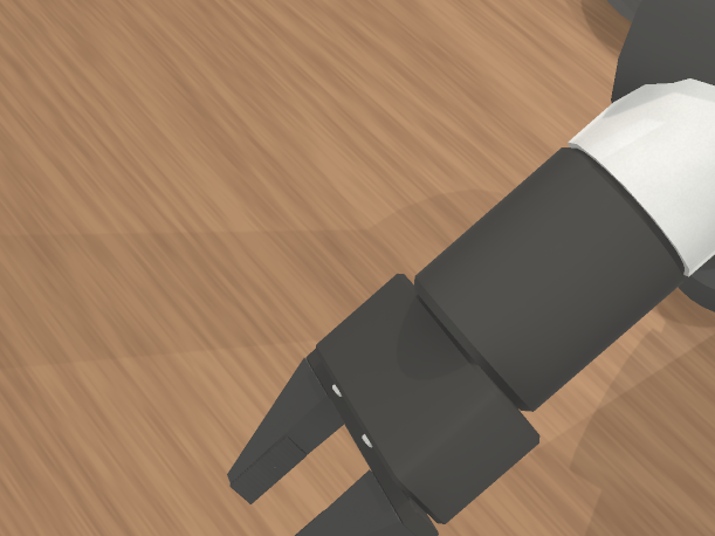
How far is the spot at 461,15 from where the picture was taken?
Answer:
40.4 inches.
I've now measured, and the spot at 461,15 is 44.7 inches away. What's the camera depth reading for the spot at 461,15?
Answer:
44.7 inches.
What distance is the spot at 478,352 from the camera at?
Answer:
18.4 inches.
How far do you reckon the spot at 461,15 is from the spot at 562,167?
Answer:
26.8 inches.
